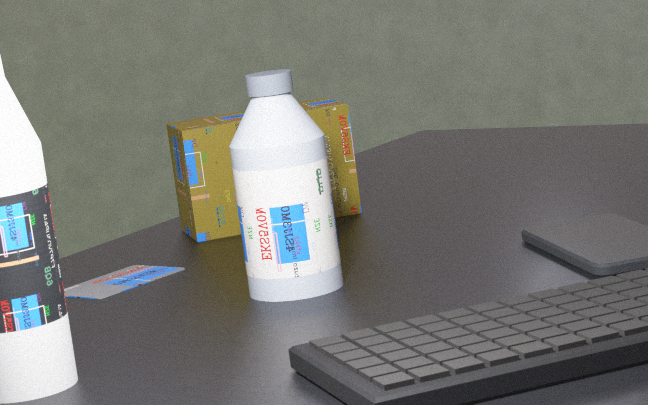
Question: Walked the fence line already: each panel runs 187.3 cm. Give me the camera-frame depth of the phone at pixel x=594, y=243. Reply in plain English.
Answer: Somewhere near 117.3 cm.

